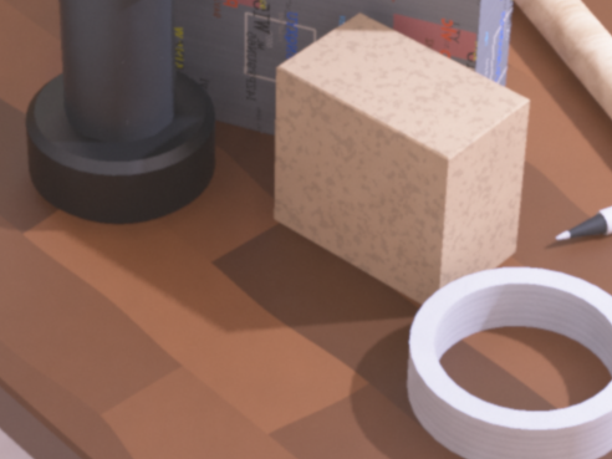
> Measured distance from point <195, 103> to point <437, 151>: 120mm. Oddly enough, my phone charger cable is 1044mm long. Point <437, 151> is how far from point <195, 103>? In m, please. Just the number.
0.12
